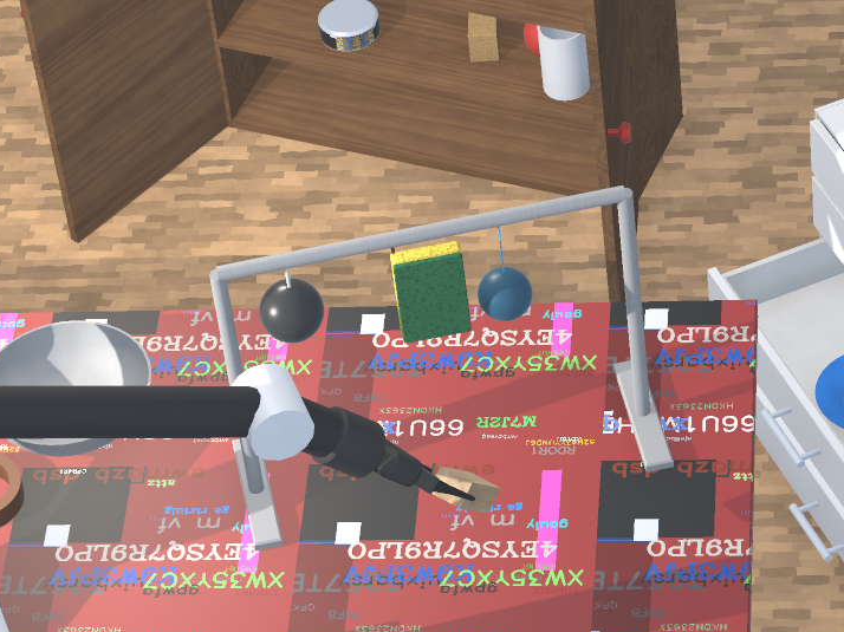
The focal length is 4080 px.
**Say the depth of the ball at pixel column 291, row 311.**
The ball at pixel column 291, row 311 sits about 415 centimetres away.

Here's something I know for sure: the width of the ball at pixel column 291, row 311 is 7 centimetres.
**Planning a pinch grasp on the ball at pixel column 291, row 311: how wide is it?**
7 centimetres

